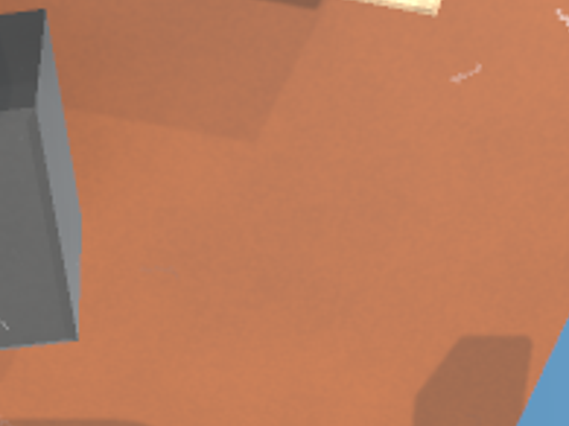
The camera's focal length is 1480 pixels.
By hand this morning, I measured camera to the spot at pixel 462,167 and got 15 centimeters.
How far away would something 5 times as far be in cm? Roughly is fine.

75 centimeters

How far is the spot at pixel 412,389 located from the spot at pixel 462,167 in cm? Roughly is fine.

~3 centimeters

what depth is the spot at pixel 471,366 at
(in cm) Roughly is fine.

~16 centimeters

